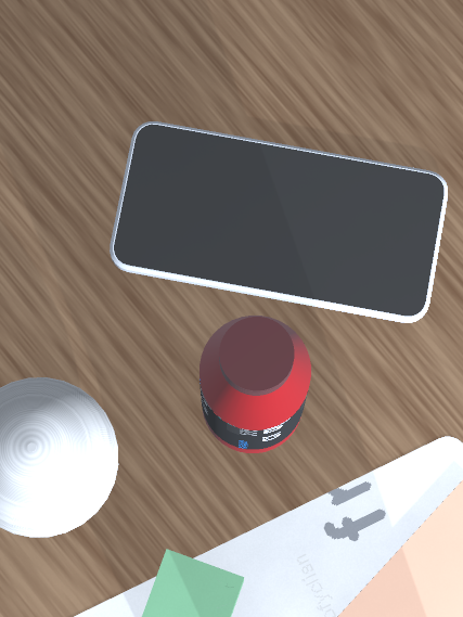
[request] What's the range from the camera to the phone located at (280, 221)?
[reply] Relative to the camera, the phone located at (280, 221) sits at a depth of 960 mm.
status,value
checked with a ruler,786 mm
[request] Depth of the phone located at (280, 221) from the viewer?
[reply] The z-distance from the camera to the phone located at (280, 221) is 786 mm.
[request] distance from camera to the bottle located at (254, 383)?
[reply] Seen from the camera, the bottle located at (254, 383) lies at a depth of 668 mm.
